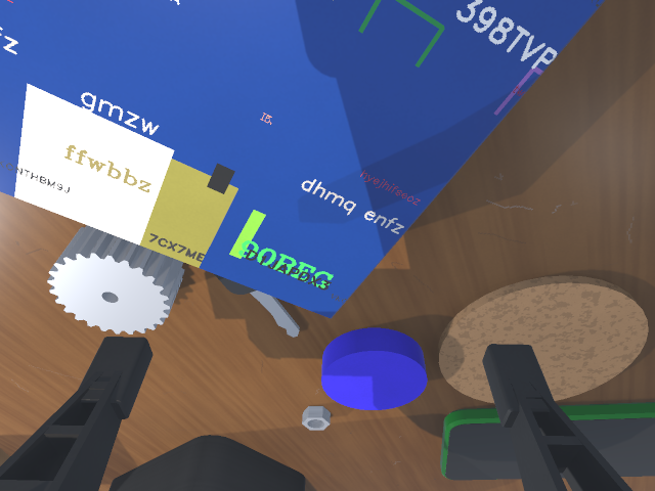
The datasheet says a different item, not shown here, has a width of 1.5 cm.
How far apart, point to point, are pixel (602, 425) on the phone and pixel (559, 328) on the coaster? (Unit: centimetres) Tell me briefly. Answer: 8 cm or so.
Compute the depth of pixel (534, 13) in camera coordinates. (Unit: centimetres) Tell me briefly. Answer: Looks like 9 cm.
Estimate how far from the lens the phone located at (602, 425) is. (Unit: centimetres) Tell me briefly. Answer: Its depth is about 23 cm.
